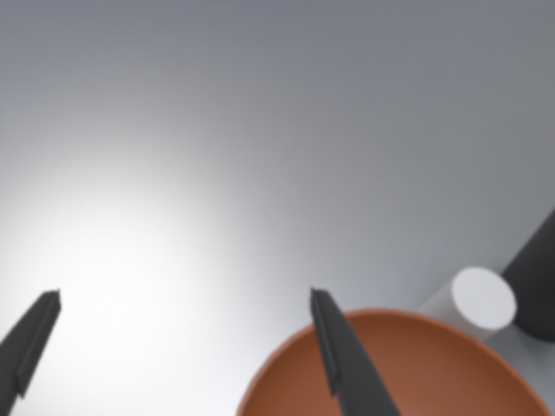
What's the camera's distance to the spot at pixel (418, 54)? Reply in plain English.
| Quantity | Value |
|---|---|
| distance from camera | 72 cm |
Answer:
Seen from the camera, the spot at pixel (418, 54) lies at a depth of 72 cm.
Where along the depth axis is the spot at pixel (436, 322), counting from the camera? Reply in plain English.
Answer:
Relative to the camera, the spot at pixel (436, 322) sits at a depth of 47.9 cm.
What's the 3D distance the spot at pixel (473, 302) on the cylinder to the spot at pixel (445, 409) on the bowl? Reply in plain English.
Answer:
The spot at pixel (473, 302) on the cylinder and the spot at pixel (445, 409) on the bowl are 9 cm apart.
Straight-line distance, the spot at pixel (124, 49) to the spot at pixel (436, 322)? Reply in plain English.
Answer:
The 3D distance between the spot at pixel (124, 49) and the spot at pixel (436, 322) comes to 41.6 cm.
